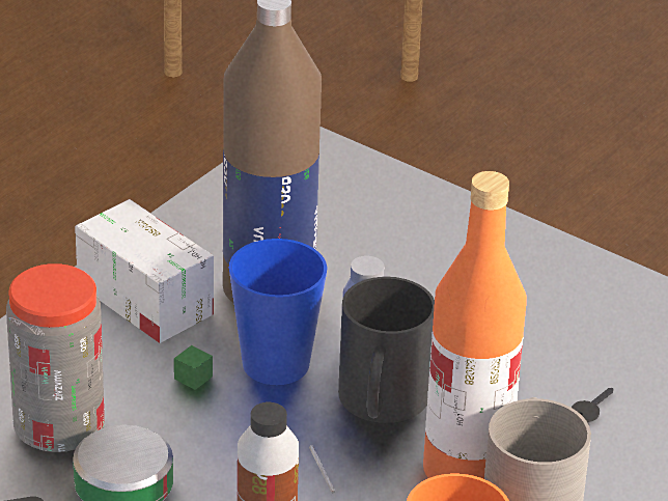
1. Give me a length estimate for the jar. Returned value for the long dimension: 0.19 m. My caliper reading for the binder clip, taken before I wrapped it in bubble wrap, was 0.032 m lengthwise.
0.19 m
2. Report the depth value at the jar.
2.41 m
